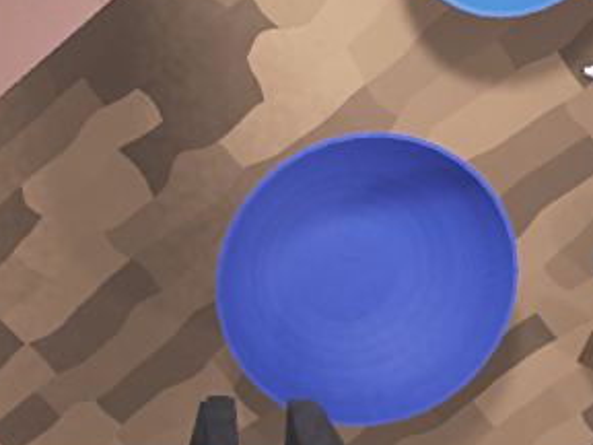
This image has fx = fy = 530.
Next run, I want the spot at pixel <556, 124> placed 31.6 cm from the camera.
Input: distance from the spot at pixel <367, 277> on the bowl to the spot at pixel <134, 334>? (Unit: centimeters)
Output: Looks like 18.1 cm.
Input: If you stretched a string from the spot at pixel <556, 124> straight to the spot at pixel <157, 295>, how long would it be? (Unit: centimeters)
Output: That's roughly 31.2 cm.
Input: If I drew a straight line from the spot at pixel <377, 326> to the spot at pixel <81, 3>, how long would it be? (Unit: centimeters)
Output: Around 109.6 cm.
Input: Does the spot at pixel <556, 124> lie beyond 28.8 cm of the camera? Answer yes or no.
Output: Yes.
